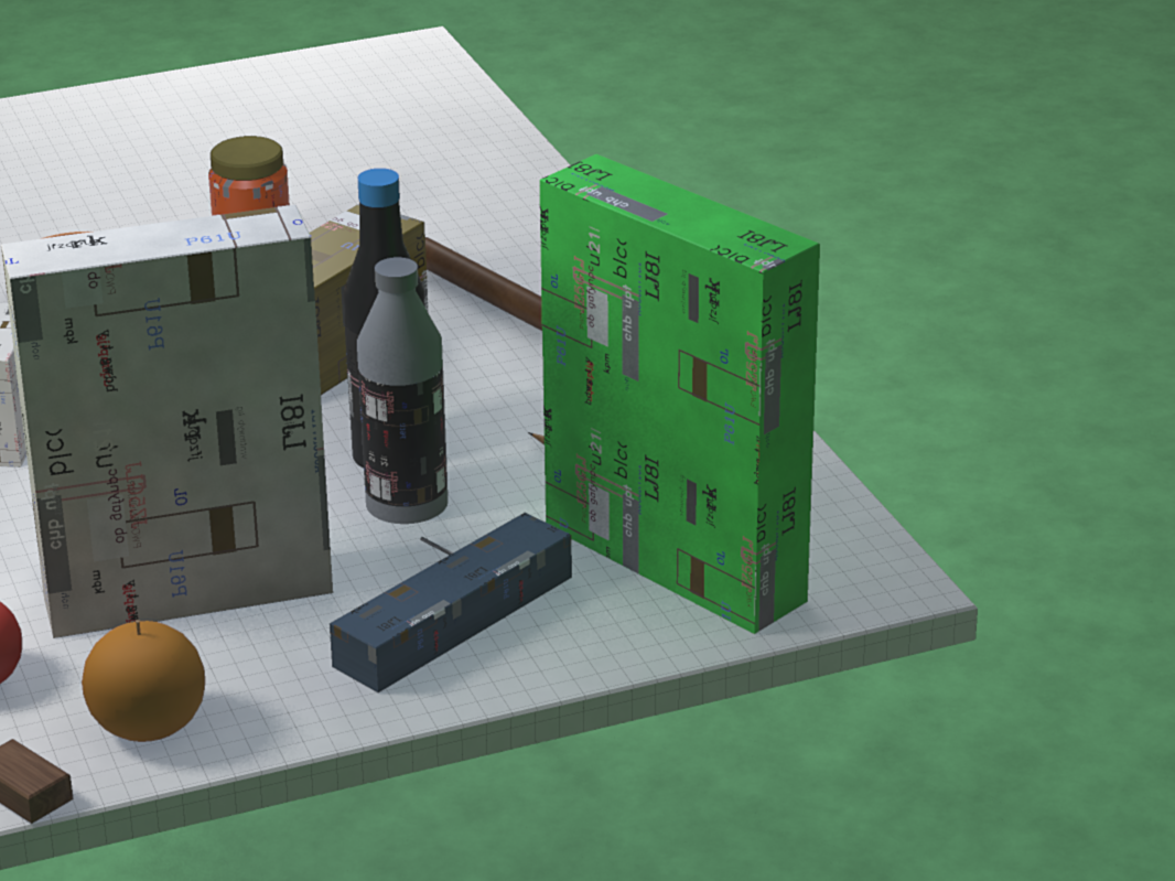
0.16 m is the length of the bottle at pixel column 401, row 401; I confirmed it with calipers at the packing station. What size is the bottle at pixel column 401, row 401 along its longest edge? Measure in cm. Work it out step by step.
Actual span ≈ 16.0 cm (as stated)
There's nothing to calculate: the length is 16.0 cm.
